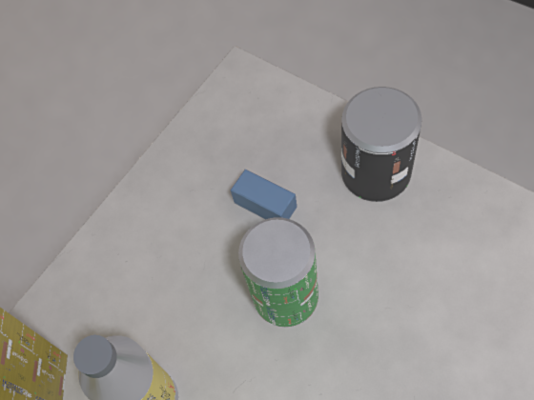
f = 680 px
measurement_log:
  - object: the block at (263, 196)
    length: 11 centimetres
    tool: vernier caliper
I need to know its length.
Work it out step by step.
Physical span ≈ 11.0 cm (from the question)
No estimate is needed, so the answer is 11.0 cm.
